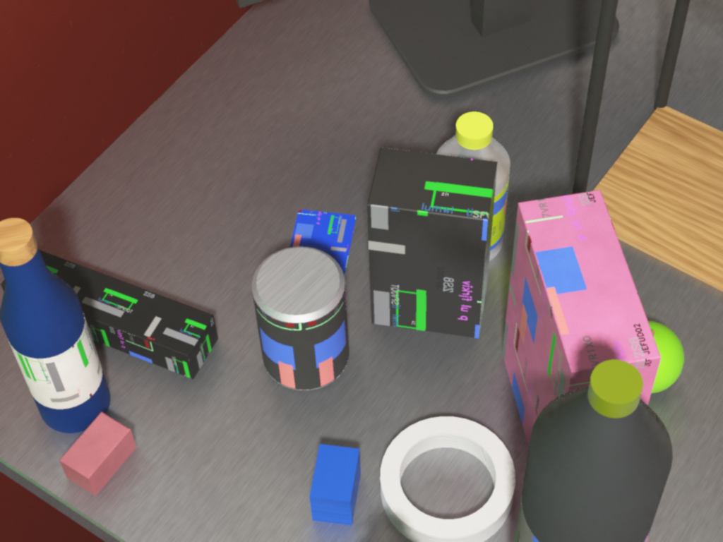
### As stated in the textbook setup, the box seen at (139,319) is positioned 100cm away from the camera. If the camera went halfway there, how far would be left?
That would be 50cm.

